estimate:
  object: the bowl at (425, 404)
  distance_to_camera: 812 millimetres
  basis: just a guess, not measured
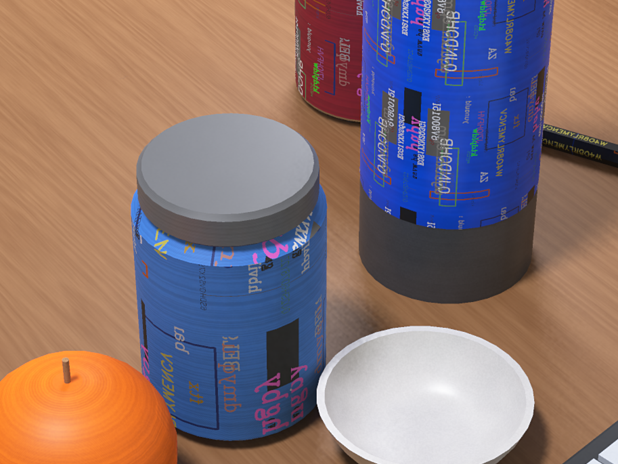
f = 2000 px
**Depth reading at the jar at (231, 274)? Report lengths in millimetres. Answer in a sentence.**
Measured from the camera, the jar at (231, 274) is 723 millimetres away.

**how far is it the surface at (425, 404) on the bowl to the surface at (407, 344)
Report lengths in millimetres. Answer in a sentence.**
A straight line from the surface at (425, 404) on the bowl to the surface at (407, 344) would be 25 millimetres long.

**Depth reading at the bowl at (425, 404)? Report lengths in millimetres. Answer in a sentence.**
The distance from the camera to the bowl at (425, 404) is 793 millimetres.

